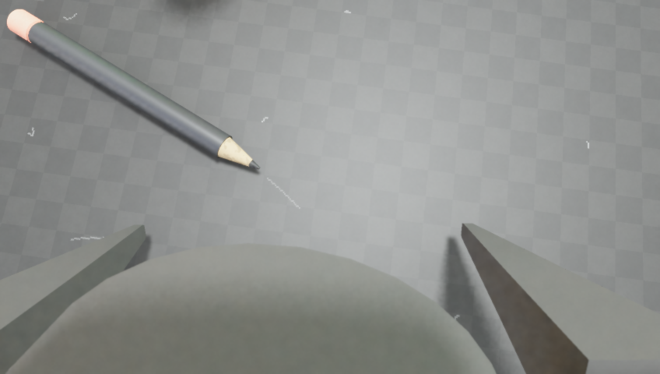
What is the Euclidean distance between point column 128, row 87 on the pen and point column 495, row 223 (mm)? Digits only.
127
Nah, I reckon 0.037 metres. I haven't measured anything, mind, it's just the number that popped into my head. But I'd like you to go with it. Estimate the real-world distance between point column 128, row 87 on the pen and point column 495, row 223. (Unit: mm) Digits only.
127
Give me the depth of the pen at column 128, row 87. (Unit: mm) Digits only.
144
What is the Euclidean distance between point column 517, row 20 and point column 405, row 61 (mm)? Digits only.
44
